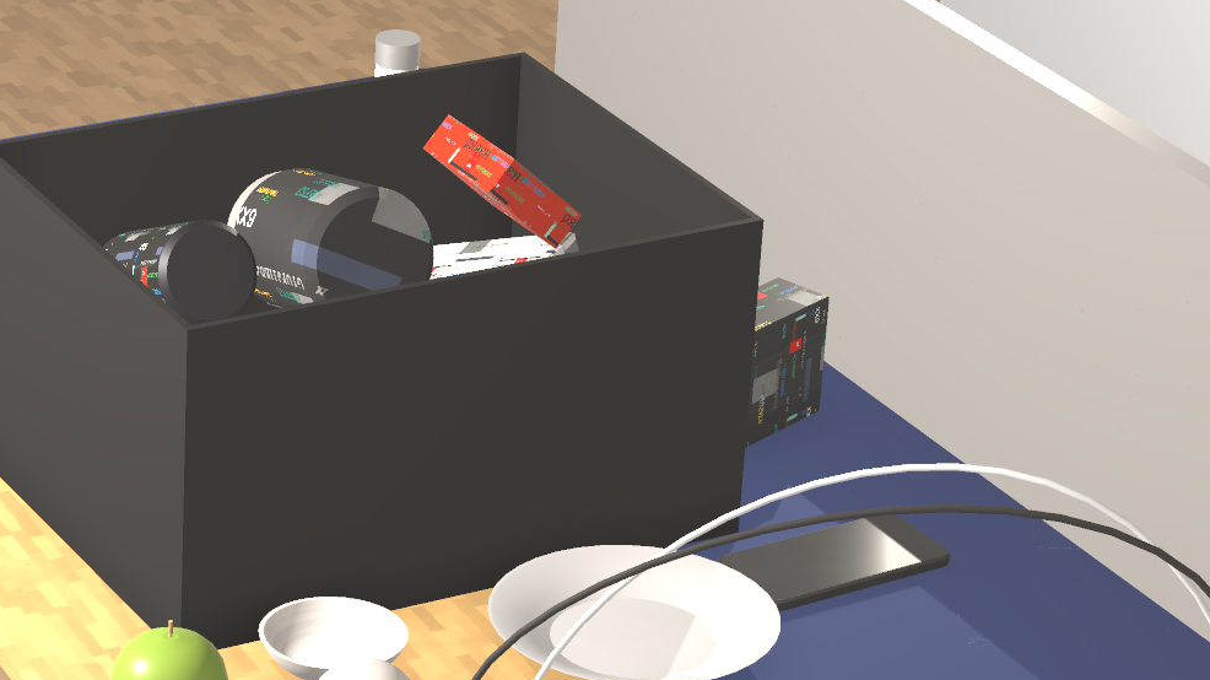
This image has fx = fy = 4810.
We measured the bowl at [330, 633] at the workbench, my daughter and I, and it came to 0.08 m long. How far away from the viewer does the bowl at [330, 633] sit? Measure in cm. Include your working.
Physical size ≈ 8.0 cm (your figure)
Edges: (268, 651), (398, 617)
Size in the image = sqrt((398 - 268)^2 + (651 - 617)^2) = 134 px
Depth = focal length * physical size / size in the image = 4810 * 8.0 / 134 = 287.2 cm
